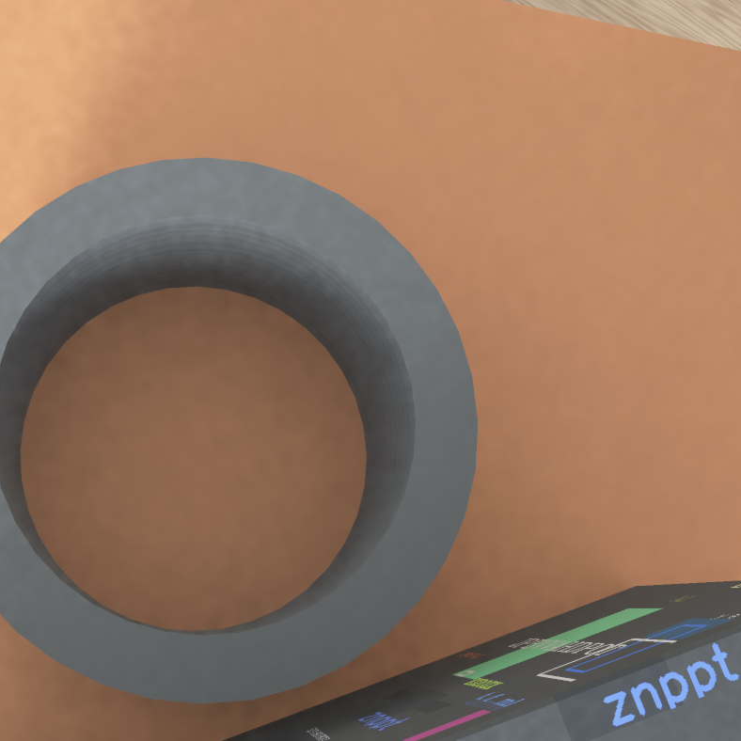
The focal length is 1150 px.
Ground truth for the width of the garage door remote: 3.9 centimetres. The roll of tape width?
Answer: 9.8 centimetres
